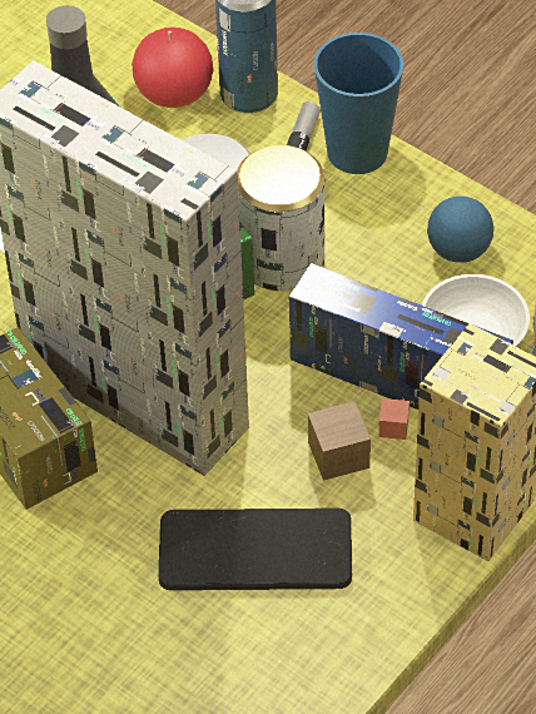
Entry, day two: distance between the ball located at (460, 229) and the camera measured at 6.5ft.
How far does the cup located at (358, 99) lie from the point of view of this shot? 6.6ft.
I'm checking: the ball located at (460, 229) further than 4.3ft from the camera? Yes.
